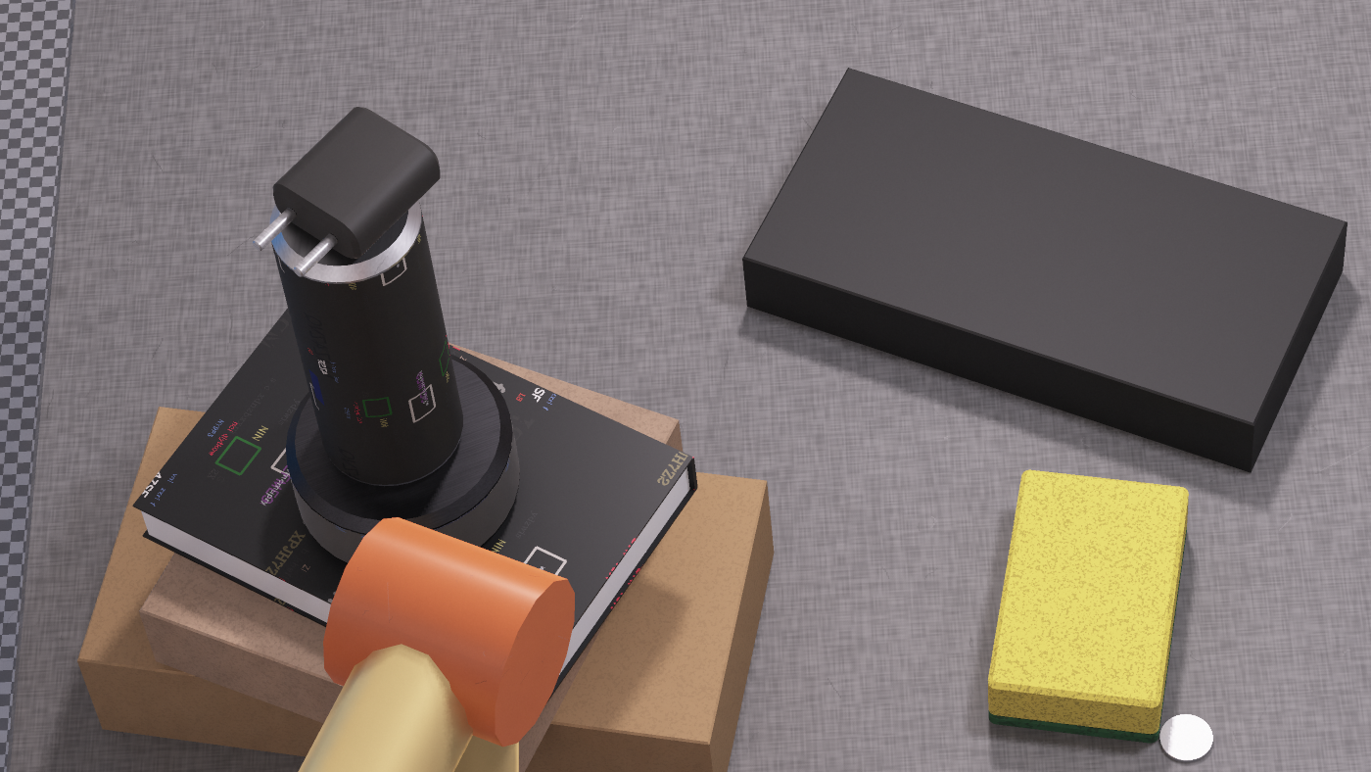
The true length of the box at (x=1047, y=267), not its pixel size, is 0.23 m.
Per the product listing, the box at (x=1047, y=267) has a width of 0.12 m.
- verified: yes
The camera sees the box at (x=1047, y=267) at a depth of 1.76 m.
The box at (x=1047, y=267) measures 0.12 m across.
